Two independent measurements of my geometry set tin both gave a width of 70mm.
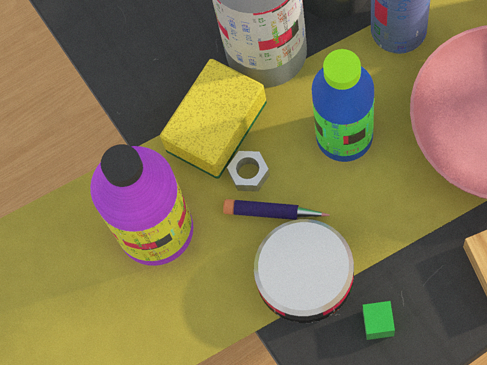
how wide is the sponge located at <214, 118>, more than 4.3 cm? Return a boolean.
True
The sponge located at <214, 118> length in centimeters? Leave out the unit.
9.3
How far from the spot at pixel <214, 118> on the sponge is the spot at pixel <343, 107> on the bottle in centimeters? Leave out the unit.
14
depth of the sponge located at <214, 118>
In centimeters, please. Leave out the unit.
107.7
